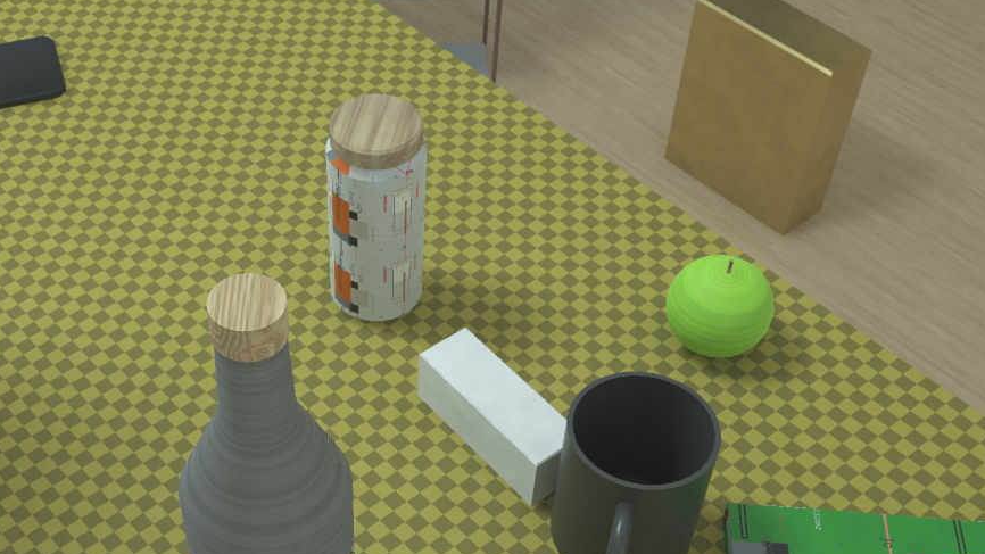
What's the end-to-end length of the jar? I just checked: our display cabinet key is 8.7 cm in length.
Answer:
14.8 cm
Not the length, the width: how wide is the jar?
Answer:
5.9 cm
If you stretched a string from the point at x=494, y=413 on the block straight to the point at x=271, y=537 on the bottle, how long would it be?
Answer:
27.2 cm
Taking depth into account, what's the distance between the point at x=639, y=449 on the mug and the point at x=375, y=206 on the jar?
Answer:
21.1 cm
